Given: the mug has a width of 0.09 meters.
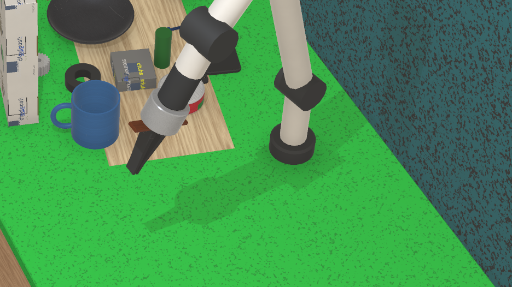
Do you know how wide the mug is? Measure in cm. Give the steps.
Actual span = 9.0 cm (as stated)
There's nothing to calculate: the width is 9.0 cm.
